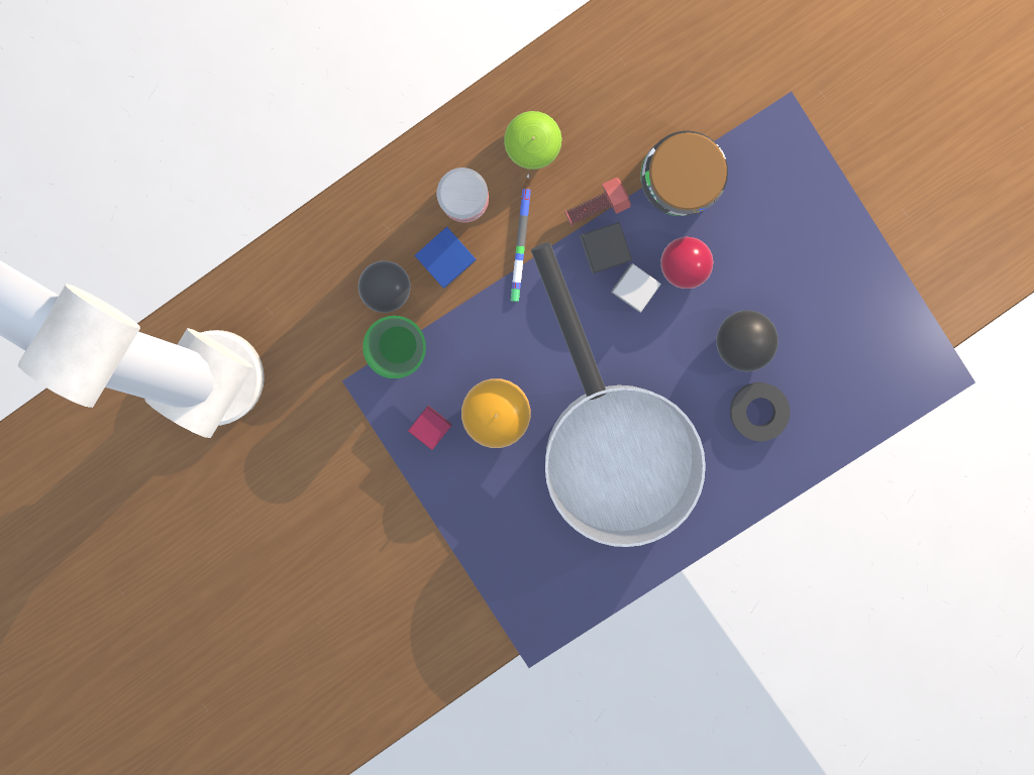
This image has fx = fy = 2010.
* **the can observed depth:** 6.8 feet.
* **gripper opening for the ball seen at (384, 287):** 0.2 feet.
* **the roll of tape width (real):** 0.2 feet.
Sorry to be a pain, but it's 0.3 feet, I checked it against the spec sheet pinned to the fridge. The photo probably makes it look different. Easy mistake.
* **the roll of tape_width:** 0.3 feet.
